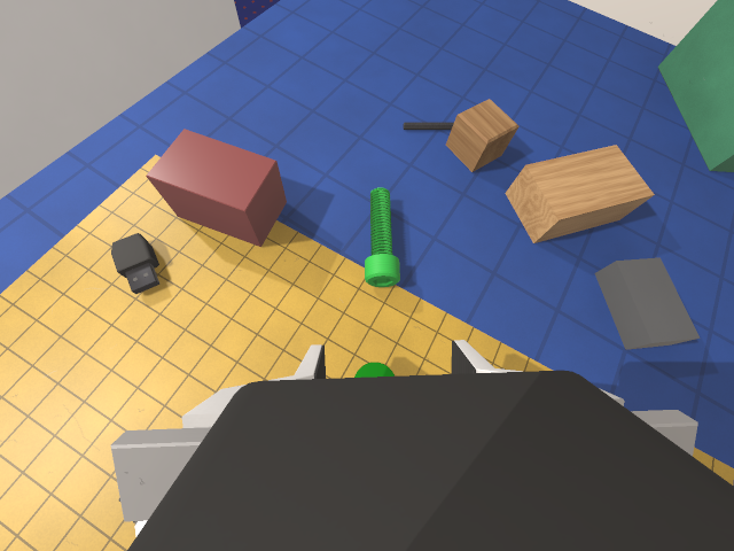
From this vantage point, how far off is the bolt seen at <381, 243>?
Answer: 0.18 m
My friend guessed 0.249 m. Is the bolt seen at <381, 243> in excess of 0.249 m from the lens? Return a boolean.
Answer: False
